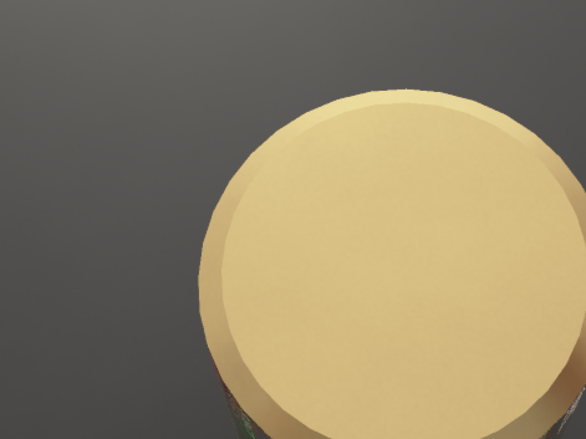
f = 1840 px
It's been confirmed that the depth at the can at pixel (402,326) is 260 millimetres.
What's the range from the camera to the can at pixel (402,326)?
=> 260 millimetres
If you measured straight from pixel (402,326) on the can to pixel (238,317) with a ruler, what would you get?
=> Approximately 23 millimetres
